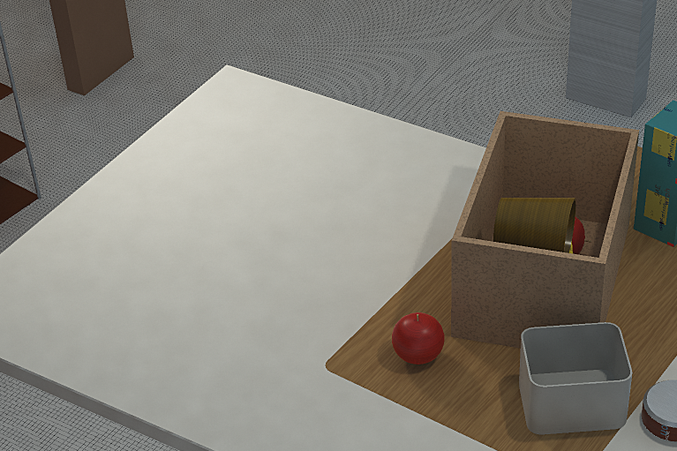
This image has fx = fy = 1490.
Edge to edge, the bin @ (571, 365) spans 0.14m.
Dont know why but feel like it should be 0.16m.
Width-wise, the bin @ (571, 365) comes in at 0.14m.
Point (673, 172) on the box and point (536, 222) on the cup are 0.26m apart.
